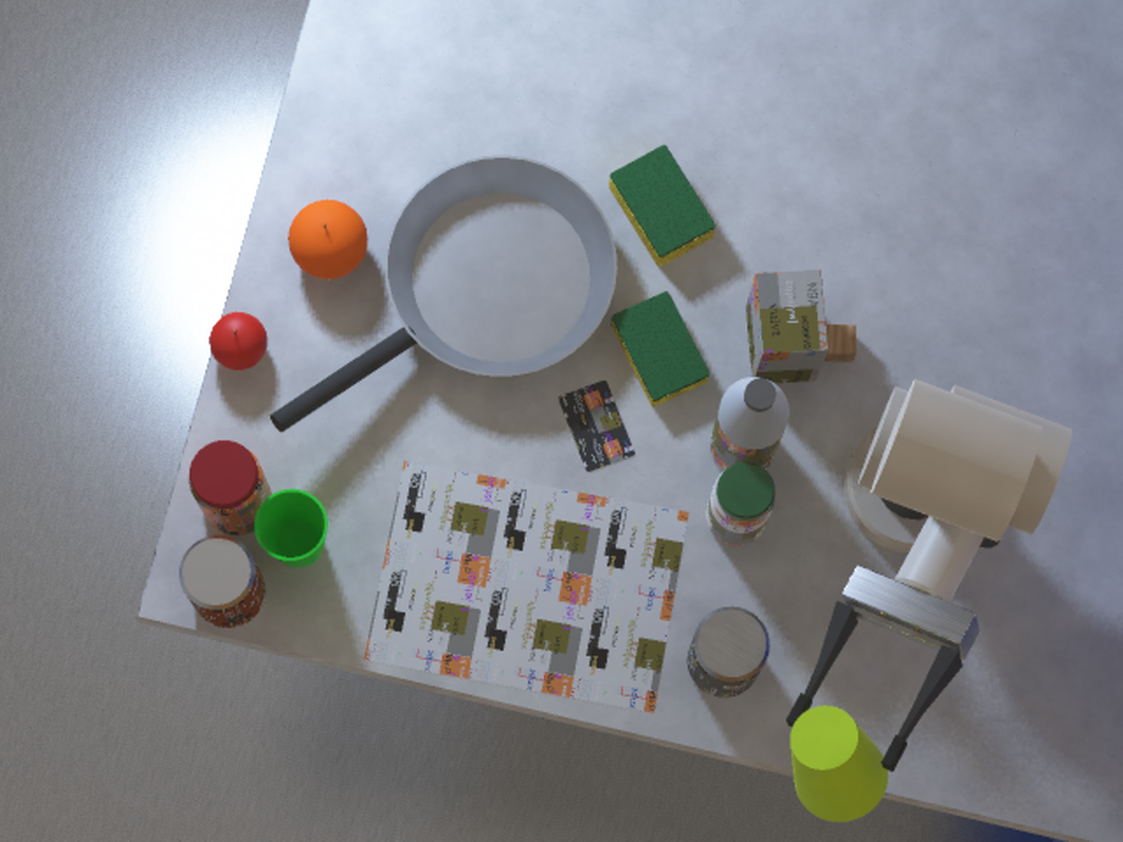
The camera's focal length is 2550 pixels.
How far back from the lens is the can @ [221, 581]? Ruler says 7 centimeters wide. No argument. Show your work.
Actual span = 7.0 cm (from the question)
Opposite edges: (192, 601), (253, 561)
Span in the image = √((253 − 192)² + (601 − 561)²) = 73 px
Depth = focal length × actual span / span in the image = 2550 × 7.0 / 73 = 244.5 cm
